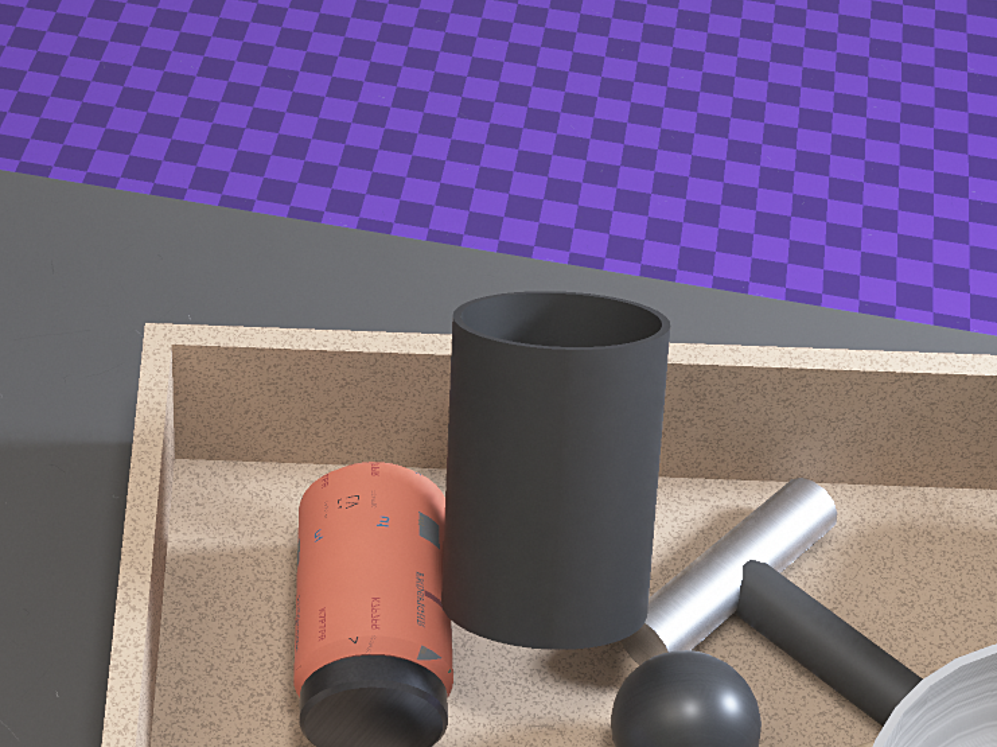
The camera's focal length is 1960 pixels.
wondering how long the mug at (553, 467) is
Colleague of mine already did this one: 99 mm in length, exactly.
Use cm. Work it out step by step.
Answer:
Physical size ≈ 9.9 cm (given)
So the length is 9.9 cm.
